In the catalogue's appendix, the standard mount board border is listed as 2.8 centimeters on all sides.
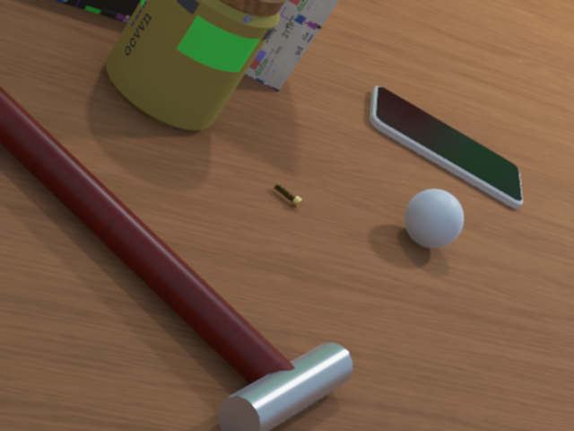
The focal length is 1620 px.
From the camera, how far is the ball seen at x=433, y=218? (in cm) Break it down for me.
Actual size ≈ 4.2 cm
Edges: (404, 218), (463, 218)
Size in pixels = 463 - 404 = 59 px
Depth = focal length · actual size / size in pixels = 1620 · 4.2 / 59 = 115.3 cm
